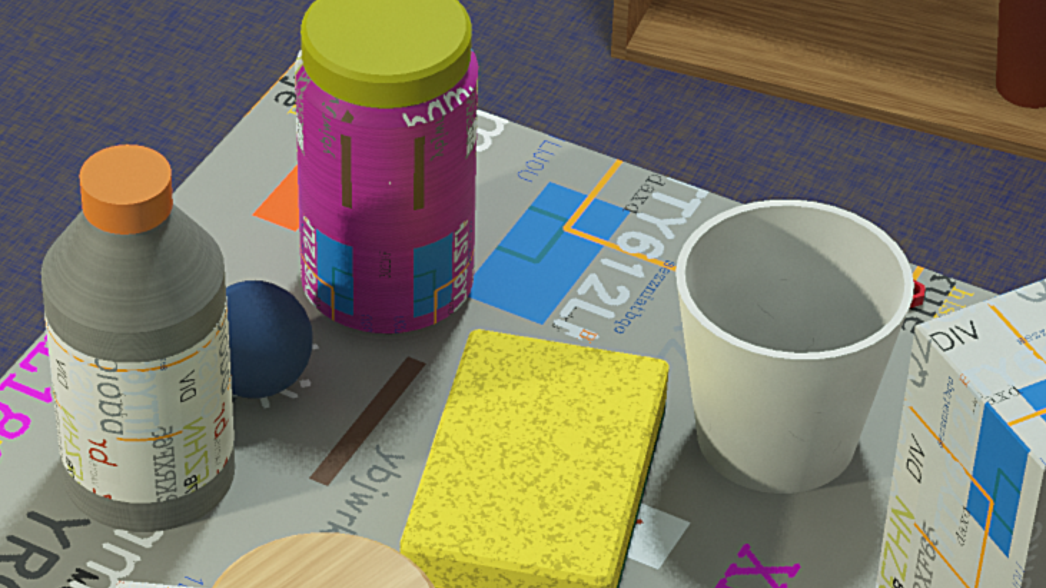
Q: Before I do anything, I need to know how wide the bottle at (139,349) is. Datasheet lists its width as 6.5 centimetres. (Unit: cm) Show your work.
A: Physical size ≈ 6.5 cm (given)
No estimate is needed, so the answer is 6.5 cm.
